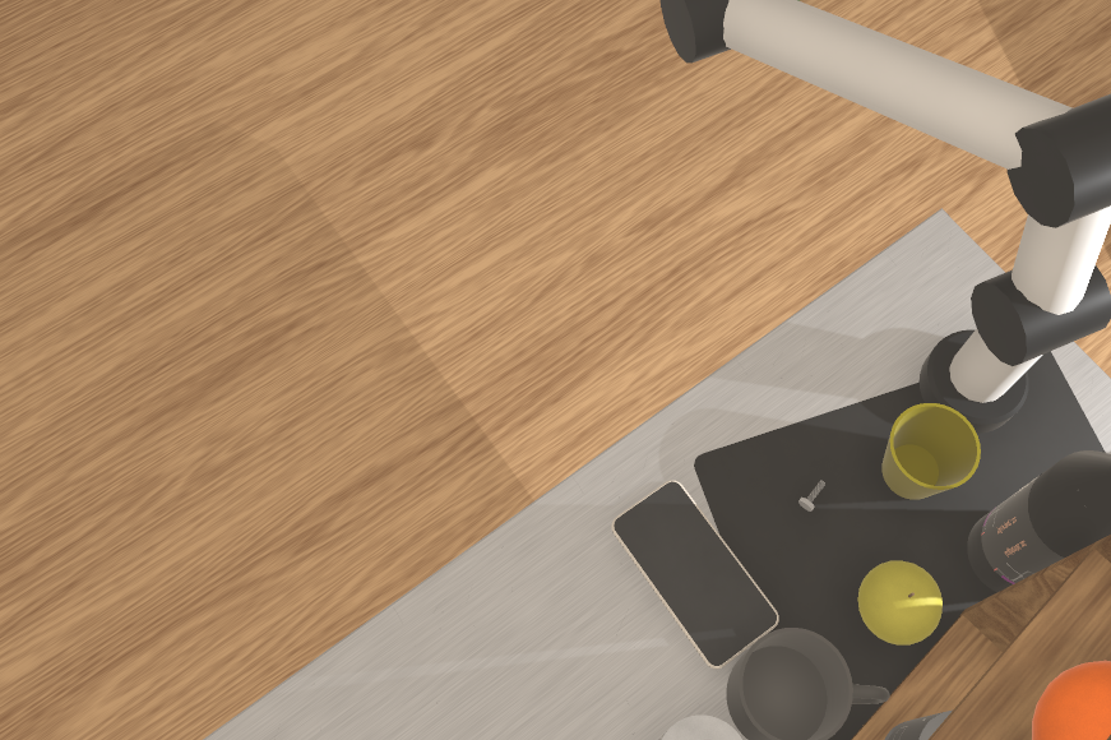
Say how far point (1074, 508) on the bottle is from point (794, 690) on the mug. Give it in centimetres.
29
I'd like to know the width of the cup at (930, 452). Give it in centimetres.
8
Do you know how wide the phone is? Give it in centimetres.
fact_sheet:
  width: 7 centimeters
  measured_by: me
7
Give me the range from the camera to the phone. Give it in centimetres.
88
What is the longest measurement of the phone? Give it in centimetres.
14
